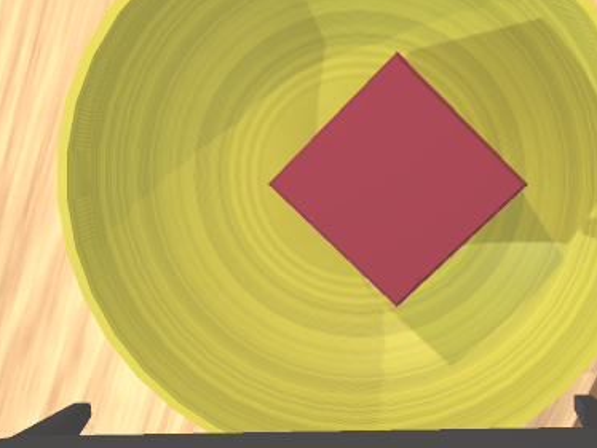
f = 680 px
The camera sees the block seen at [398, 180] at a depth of 18 cm.
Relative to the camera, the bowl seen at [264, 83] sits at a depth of 23.1 cm.
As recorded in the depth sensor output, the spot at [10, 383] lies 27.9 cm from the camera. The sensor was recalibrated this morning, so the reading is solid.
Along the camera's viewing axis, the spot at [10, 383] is 27.9 cm out.
